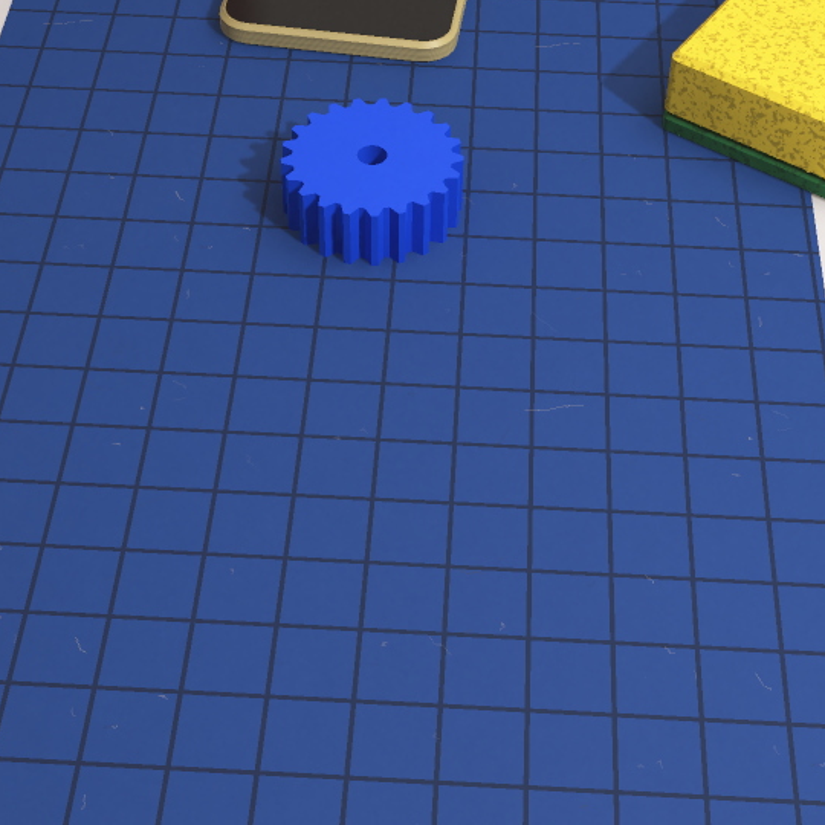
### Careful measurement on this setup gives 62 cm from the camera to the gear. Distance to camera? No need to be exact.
62 cm.

